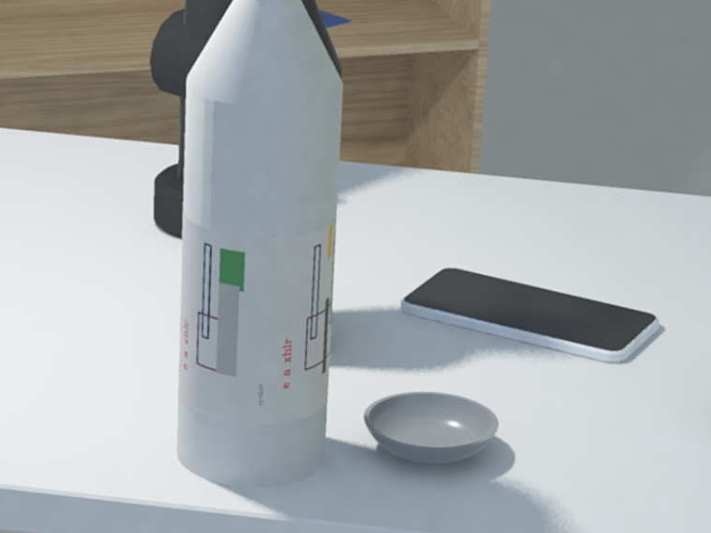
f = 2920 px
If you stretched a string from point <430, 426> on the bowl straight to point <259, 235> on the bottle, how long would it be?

0.2 m

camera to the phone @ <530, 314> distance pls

1.93 m

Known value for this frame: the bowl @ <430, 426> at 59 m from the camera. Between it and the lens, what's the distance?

About 1.77 m, going by the photo. Is 59 m a typo?

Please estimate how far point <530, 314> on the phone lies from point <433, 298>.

0.07 m

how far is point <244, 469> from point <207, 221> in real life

0.15 m

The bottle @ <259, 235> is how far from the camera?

1.63 m

